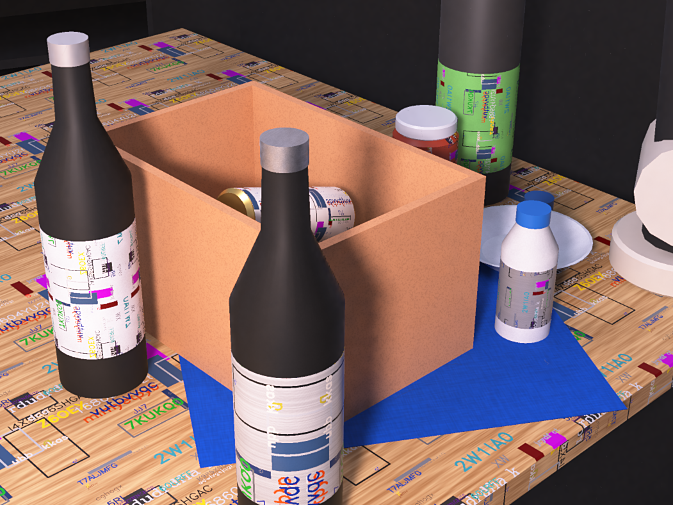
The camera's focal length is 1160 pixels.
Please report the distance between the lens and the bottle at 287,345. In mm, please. Close to 731 mm.
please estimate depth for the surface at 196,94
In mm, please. The depth is 1581 mm.
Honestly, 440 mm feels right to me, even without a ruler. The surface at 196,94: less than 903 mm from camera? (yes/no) No
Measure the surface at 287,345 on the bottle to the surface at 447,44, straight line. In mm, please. Close to 581 mm.
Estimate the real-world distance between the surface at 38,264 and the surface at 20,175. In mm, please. I'd say 219 mm.
